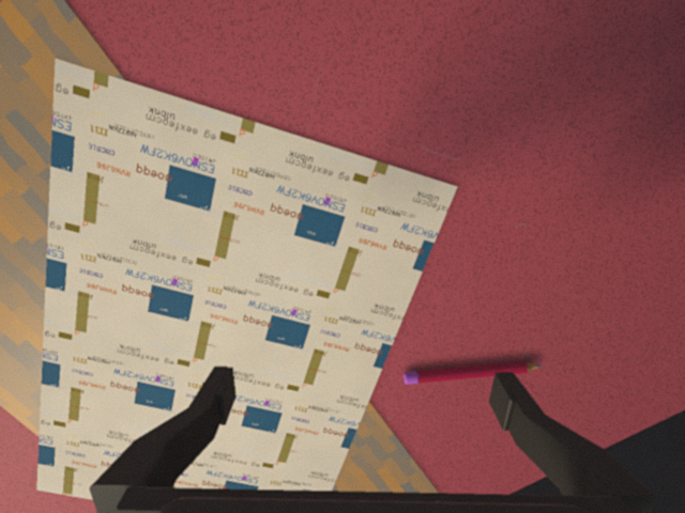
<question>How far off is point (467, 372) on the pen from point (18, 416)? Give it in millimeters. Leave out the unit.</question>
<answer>301</answer>
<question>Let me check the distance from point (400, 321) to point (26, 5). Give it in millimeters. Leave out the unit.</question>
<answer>247</answer>
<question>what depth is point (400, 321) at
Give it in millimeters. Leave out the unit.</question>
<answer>232</answer>
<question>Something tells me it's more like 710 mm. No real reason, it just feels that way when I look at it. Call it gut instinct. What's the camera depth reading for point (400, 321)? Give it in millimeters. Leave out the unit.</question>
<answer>232</answer>
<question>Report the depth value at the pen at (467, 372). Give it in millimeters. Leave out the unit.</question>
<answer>240</answer>
